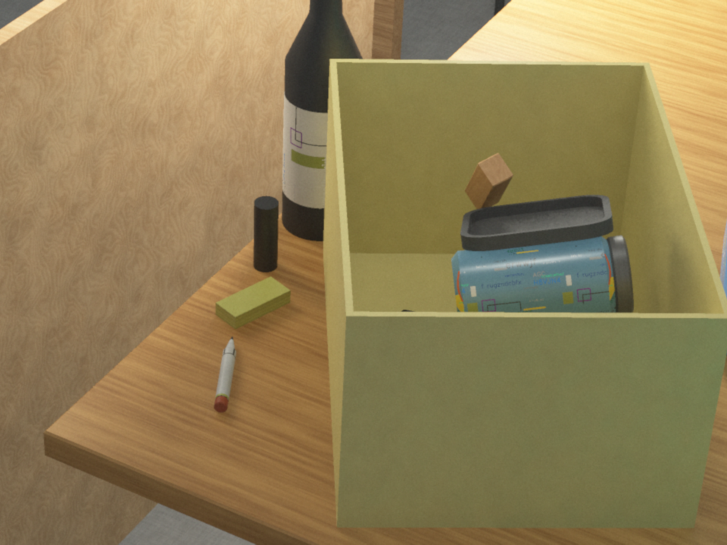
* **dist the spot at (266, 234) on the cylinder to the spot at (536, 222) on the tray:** 1 foot
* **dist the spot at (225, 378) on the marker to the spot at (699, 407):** 1.4 feet
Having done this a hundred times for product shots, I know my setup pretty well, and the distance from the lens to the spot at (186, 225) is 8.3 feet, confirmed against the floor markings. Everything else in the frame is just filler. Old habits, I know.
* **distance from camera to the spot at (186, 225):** 8.3 feet
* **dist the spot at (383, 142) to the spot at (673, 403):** 1.5 feet
